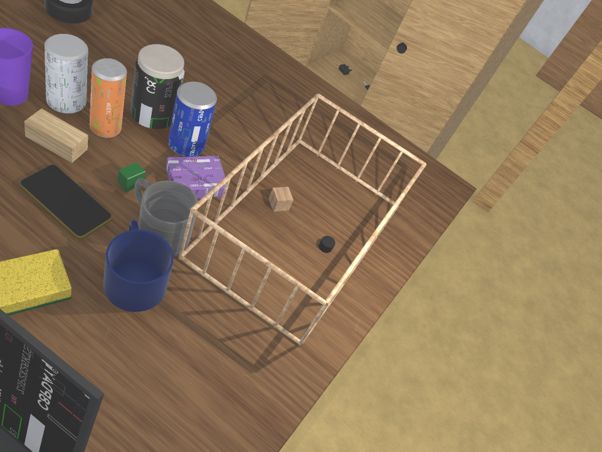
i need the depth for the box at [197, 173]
102 cm
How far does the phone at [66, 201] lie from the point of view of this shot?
93 cm
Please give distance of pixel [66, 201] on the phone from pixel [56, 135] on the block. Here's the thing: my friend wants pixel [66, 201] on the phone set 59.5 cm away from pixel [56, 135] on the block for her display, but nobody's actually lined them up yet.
11.9 cm
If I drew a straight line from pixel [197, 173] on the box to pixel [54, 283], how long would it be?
30.5 cm
